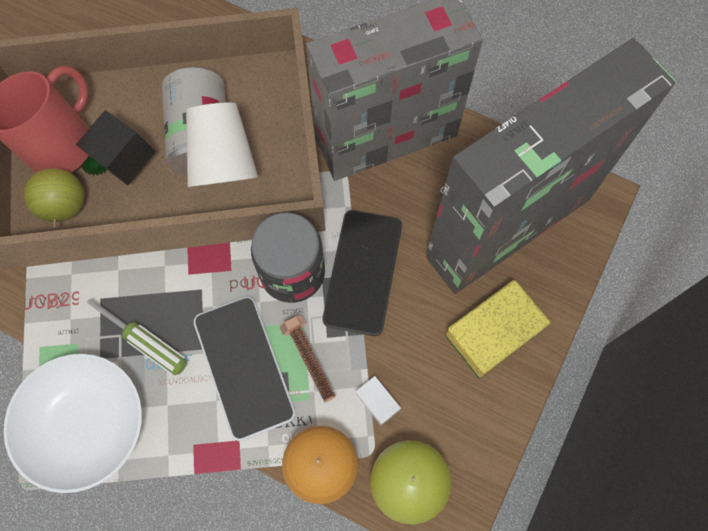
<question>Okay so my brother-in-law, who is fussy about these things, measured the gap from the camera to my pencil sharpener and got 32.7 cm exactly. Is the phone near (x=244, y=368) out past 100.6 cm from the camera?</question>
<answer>No.</answer>
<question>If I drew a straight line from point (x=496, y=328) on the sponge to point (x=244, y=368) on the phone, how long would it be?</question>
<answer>Around 28.2 cm, point to point.</answer>
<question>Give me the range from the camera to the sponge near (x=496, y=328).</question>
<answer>Approximately 84.5 cm.</answer>
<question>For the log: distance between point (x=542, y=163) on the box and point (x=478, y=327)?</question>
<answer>Roughly 24.9 cm.</answer>
